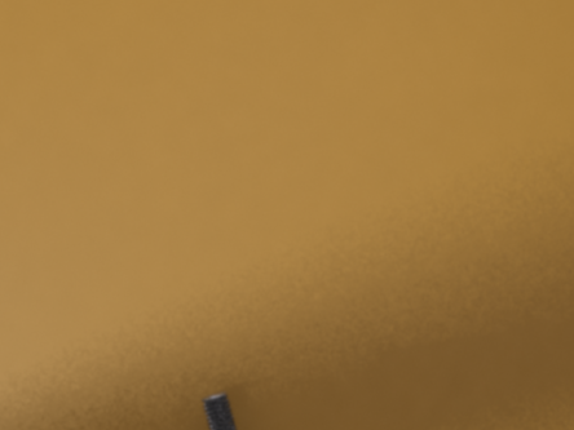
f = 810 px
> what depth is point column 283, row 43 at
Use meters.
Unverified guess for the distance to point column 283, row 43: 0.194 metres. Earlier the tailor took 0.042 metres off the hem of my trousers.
0.25
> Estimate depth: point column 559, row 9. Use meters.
0.244
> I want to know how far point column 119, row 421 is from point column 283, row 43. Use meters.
0.125
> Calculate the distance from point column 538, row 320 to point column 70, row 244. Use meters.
0.142
